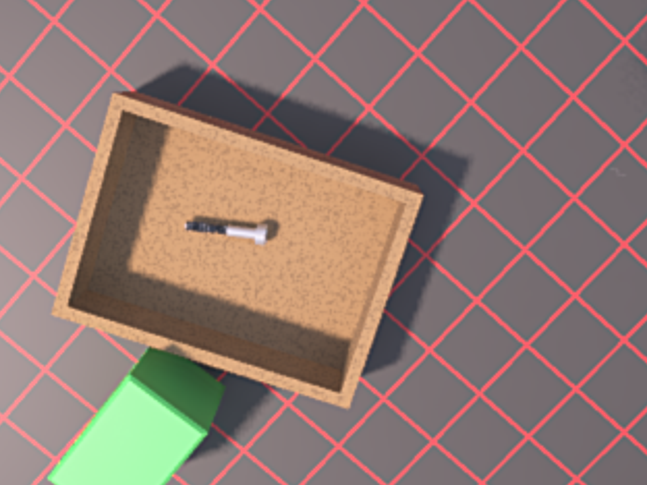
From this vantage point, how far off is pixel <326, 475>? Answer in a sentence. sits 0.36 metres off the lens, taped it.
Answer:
The depth of pixel <326, 475> is 0.36 metres.
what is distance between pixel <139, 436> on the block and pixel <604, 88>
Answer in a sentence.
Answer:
As the crow flies, pixel <139, 436> on the block to pixel <604, 88> is 0.19 metres.
